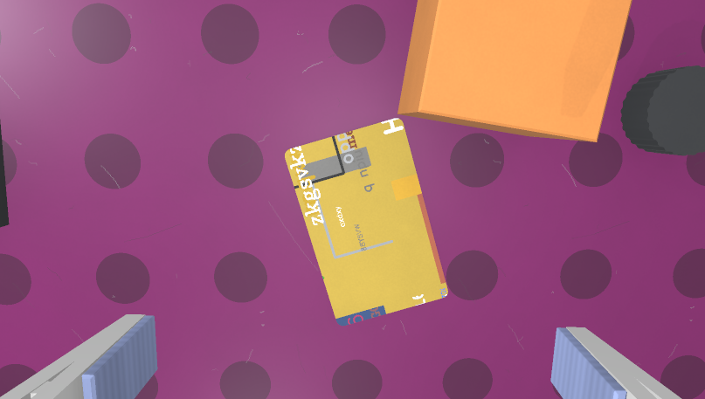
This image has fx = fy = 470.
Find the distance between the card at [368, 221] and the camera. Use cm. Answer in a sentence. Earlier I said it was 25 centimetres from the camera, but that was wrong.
That's 21 centimetres.

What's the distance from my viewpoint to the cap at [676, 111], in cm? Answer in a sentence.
The depth is 19 centimetres.

